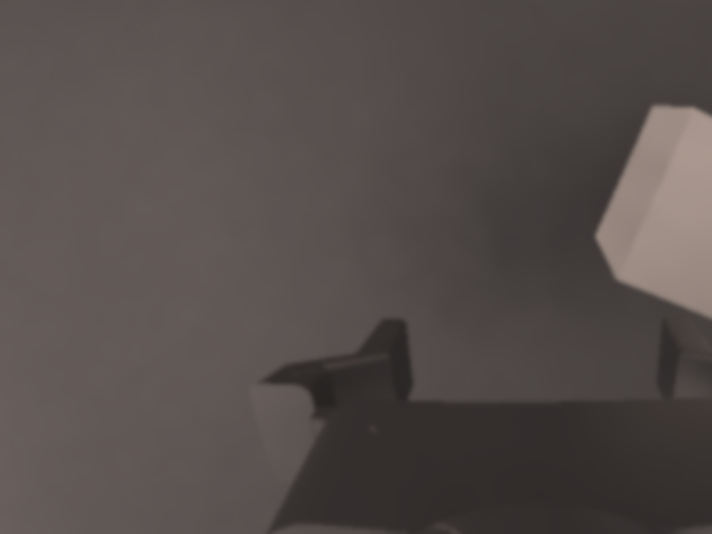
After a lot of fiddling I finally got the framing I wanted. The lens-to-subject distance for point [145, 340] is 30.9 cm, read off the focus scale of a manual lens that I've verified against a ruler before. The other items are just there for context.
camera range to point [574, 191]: 21.9 cm
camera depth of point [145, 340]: 30.9 cm
